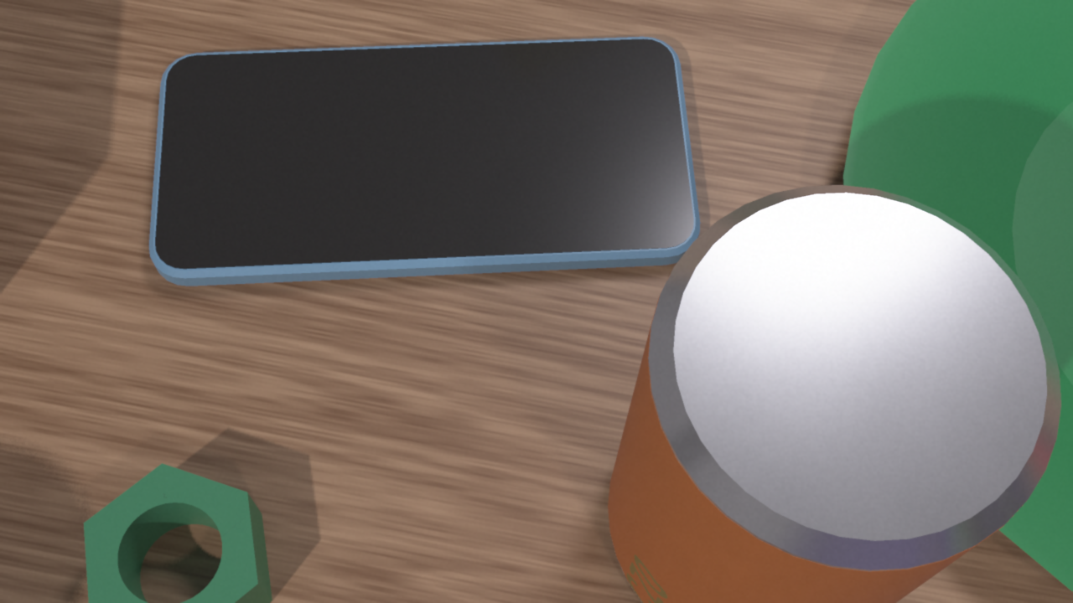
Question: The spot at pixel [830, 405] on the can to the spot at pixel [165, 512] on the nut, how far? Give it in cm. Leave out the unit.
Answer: 16.9

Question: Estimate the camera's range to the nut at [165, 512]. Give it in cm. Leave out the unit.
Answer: 31.2

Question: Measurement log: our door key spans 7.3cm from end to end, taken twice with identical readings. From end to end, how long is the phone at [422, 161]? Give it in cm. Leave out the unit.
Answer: 14.9

